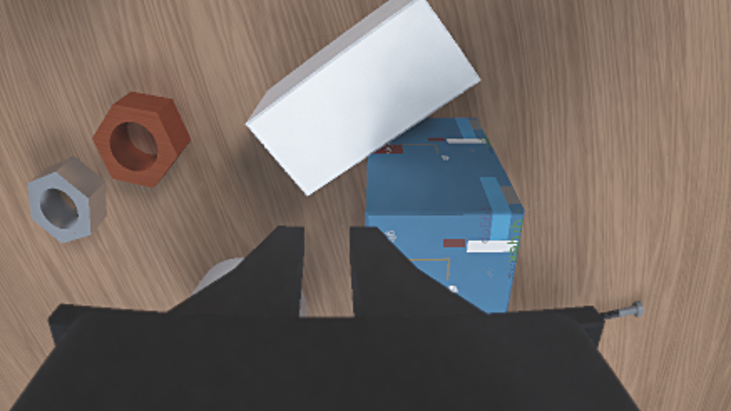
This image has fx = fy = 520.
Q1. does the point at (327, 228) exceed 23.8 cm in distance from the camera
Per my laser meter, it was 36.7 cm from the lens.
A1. Yes

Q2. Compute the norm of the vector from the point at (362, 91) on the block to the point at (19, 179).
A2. Approx. 29.5 cm

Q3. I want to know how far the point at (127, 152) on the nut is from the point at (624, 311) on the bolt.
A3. Approx. 39.9 cm

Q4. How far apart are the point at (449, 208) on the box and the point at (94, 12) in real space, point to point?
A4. Approx. 25.6 cm

